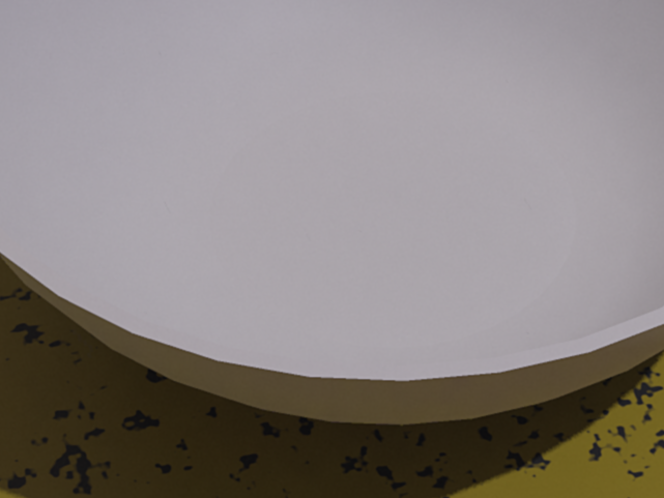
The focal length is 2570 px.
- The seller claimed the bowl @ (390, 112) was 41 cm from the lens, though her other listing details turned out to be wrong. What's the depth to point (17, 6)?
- Looks like 46.5 cm.
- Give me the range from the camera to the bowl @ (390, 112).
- Depth: 48.7 cm.
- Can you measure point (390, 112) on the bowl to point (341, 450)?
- Somewhere around 8.1 cm.
